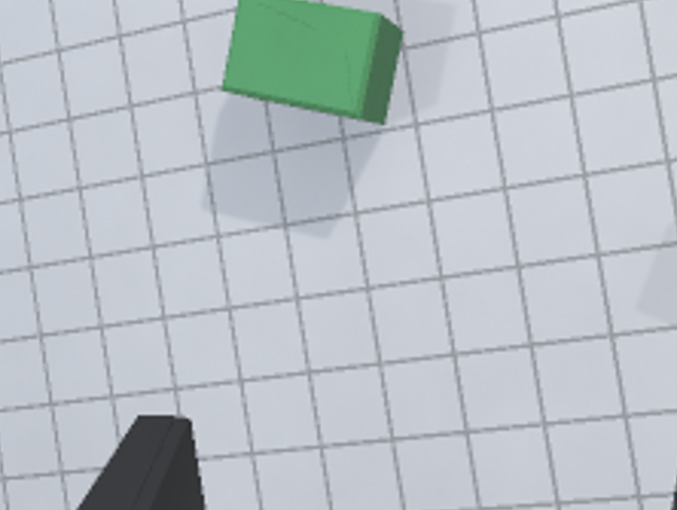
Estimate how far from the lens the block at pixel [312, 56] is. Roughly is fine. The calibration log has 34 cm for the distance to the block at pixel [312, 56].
34 cm
